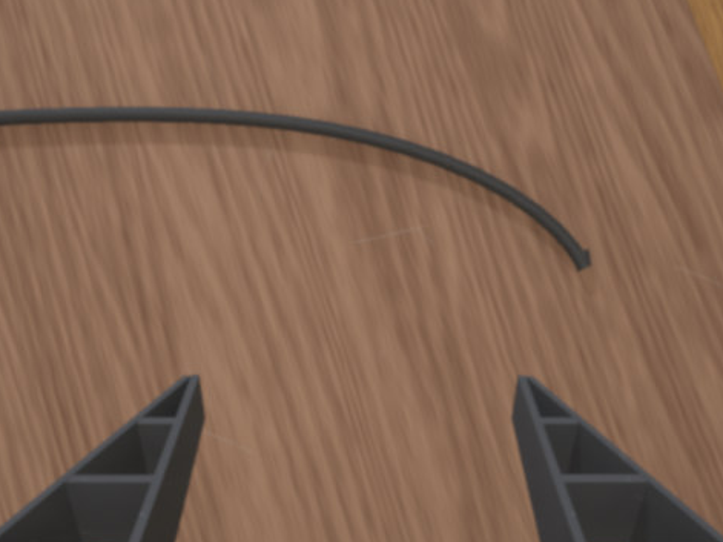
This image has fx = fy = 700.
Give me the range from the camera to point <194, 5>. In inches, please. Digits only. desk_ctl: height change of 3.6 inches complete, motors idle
13
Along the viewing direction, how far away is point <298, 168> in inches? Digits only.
12.7
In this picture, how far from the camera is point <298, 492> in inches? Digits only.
12
